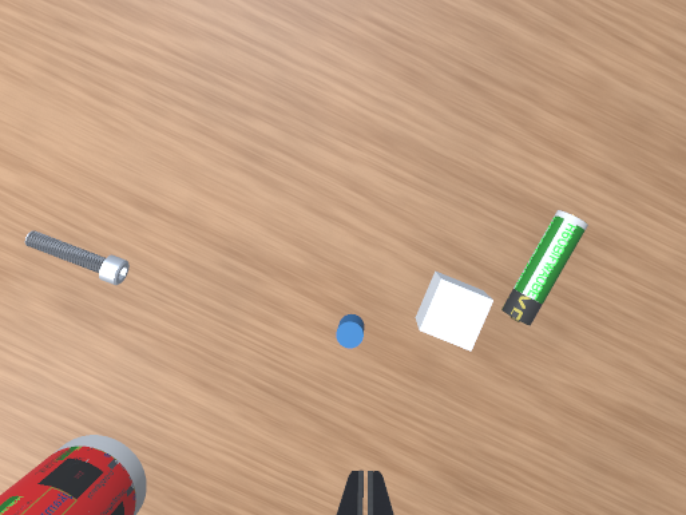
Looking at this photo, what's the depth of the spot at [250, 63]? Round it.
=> Roughly 31 cm
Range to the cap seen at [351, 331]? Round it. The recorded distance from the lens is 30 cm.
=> 30 cm
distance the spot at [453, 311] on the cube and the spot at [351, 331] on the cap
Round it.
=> Roughly 6 cm
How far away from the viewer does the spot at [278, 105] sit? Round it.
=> Roughly 31 cm
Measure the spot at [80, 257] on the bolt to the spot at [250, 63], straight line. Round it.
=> Roughly 15 cm
